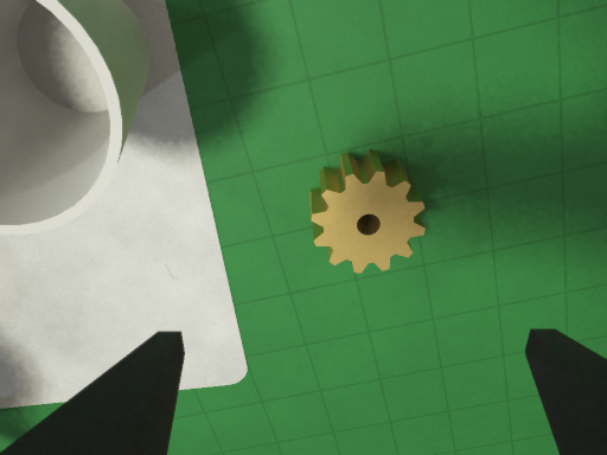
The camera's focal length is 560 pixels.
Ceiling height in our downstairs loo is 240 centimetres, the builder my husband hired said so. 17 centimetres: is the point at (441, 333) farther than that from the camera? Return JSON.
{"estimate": true}
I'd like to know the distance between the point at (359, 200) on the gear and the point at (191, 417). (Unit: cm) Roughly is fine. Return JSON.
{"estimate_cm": 16}
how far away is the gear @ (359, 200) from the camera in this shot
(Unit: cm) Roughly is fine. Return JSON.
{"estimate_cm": 21}
